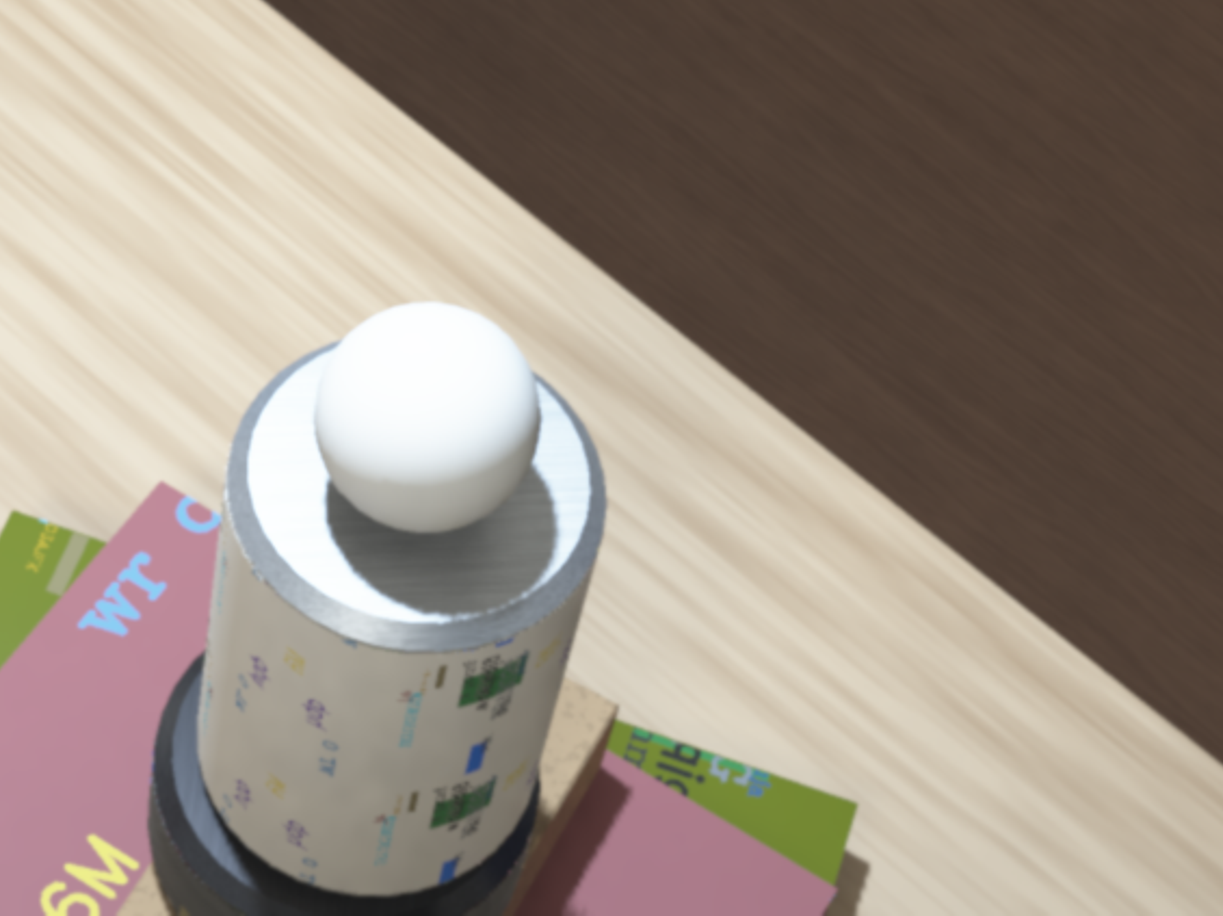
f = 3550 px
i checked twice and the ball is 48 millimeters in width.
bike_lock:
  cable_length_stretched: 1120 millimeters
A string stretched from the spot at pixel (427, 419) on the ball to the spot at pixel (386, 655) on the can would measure 58 millimeters.
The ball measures 48 millimeters across.
